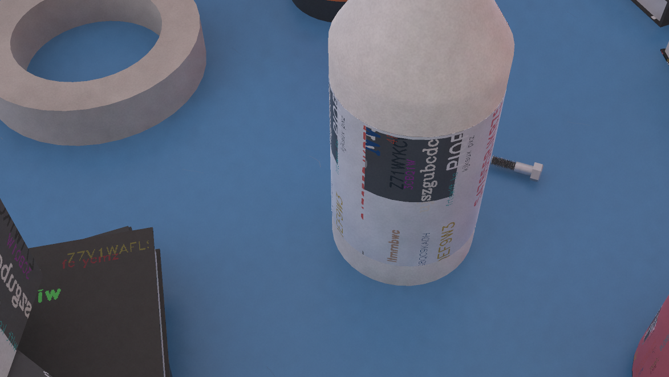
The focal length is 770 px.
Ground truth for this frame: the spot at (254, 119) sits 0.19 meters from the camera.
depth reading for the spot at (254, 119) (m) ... 0.19
